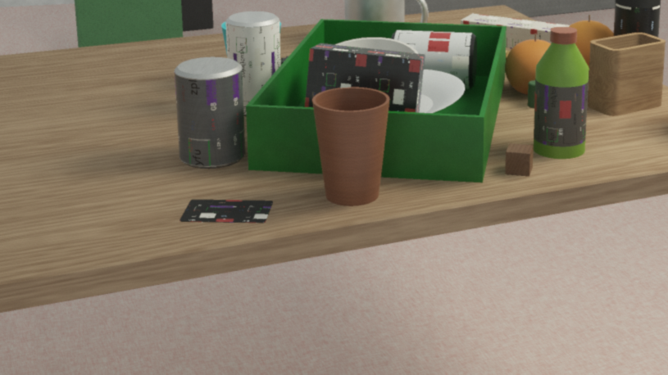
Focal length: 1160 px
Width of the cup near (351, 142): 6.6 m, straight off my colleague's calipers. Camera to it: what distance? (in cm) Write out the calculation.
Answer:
6.6 m can't be right, so I'll go by the picture.
Physical size ≈ 6.6 cm
Endpoints: (319, 146), (383, 146)
Size in pixels = 383 - 319 = 64 px
Depth = focal length * physical size / size in pixels = 1160 * 6.6 / 64 = 119.6 cm
